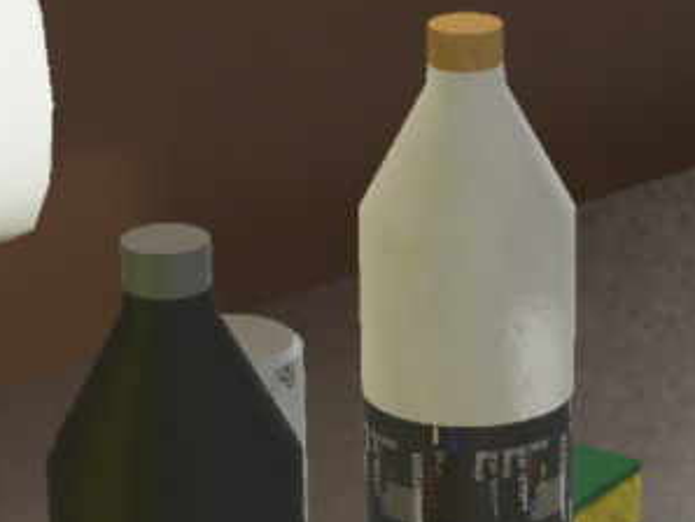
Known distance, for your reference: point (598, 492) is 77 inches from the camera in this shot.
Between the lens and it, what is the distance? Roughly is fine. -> 77 inches
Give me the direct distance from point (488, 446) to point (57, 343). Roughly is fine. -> 28 inches
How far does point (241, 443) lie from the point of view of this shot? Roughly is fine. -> 54 inches
